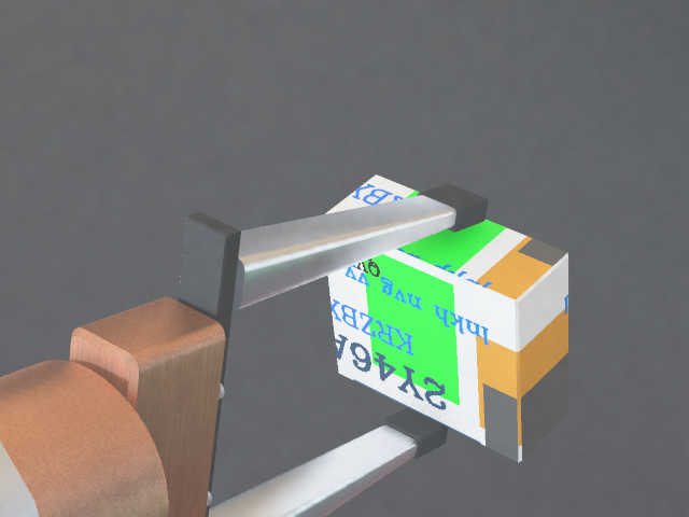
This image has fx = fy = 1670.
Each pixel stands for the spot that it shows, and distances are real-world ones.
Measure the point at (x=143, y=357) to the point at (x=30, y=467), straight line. 4.6 cm
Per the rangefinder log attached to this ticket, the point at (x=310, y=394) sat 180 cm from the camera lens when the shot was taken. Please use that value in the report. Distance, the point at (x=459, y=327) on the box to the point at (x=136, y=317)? 14.1 cm
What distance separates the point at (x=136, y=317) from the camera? 47.6 cm
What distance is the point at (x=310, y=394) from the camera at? 180 cm
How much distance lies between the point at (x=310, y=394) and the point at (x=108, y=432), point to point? 136.1 cm
